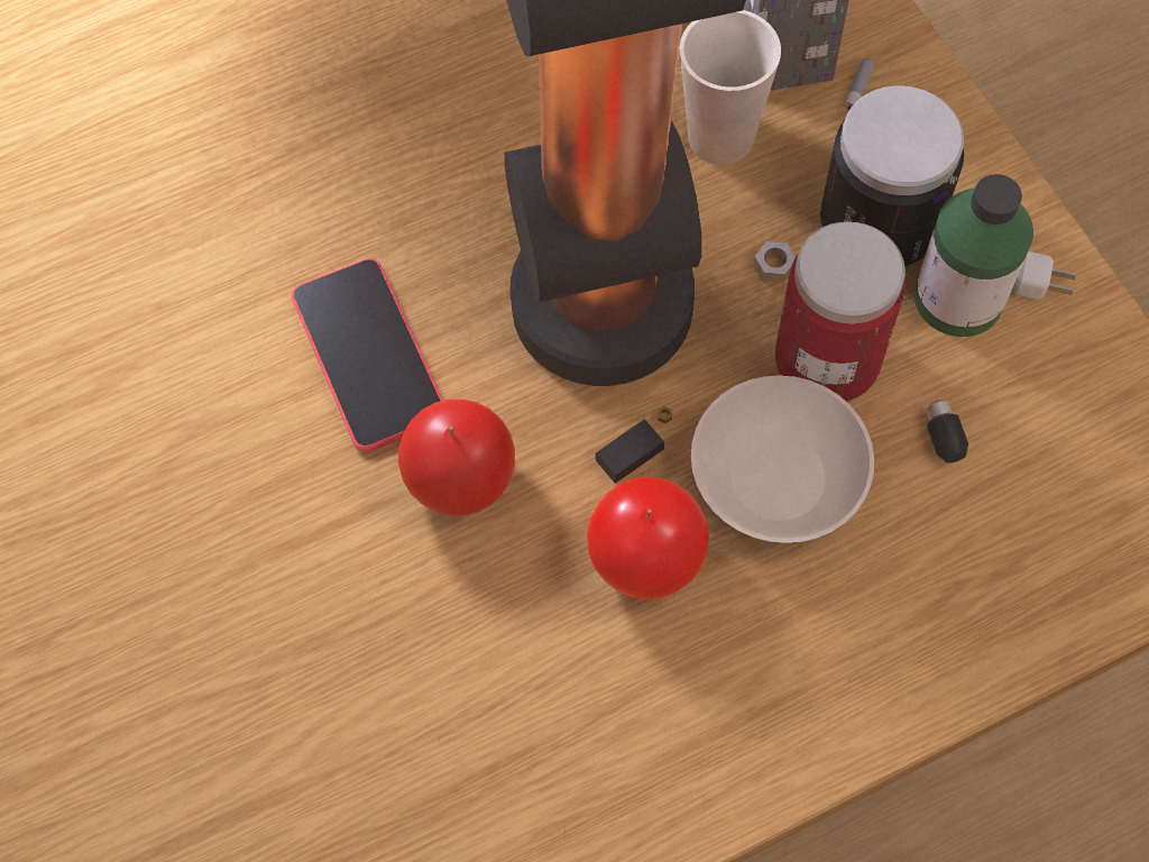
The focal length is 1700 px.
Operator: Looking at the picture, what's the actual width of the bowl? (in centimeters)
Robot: About 12 centimetres.
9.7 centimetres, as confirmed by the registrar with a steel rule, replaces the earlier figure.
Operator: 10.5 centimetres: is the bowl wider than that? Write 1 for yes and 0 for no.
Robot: 0
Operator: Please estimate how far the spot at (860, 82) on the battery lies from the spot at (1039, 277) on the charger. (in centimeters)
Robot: About 17 centimetres.
